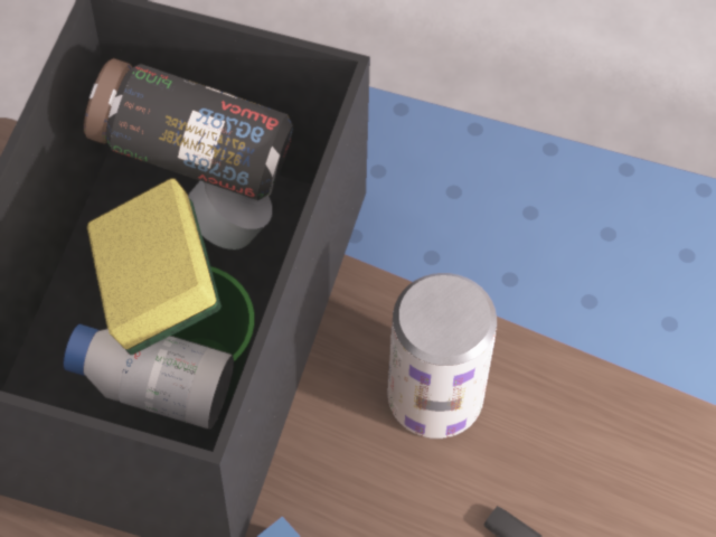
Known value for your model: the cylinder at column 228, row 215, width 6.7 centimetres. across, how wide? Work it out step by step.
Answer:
True span ≈ 6.7 cm (as stated)
Answer: 6.7 cm
